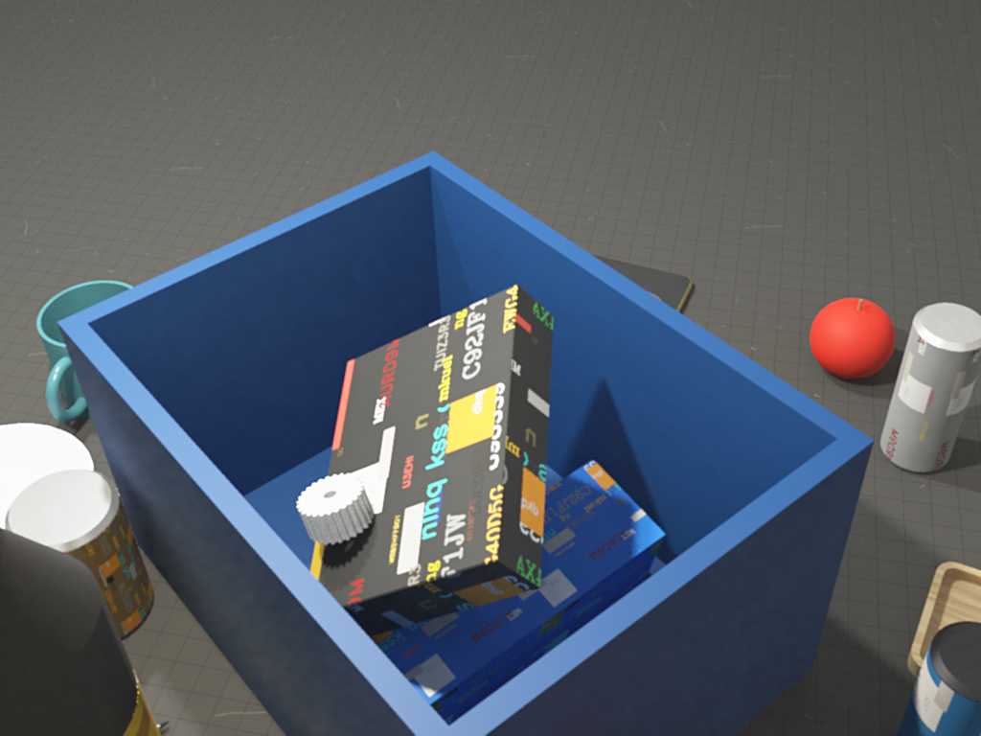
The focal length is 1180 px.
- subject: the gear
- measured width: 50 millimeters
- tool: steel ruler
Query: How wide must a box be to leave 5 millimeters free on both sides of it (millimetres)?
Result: 60
